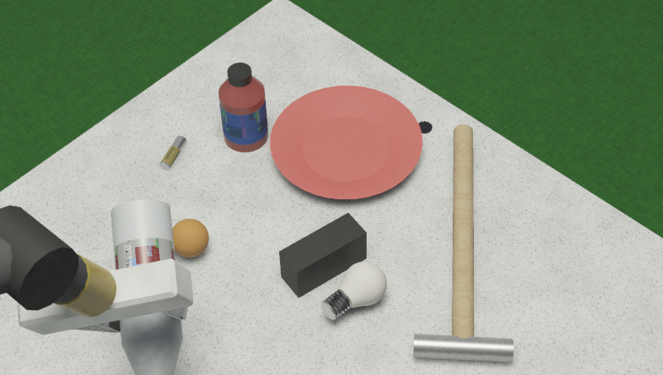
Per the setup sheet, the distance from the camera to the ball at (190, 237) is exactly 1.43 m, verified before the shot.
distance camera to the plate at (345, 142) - 1.57 m
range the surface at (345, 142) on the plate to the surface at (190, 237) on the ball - 0.26 m
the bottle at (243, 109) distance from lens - 1.51 m
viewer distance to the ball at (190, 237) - 1.43 m
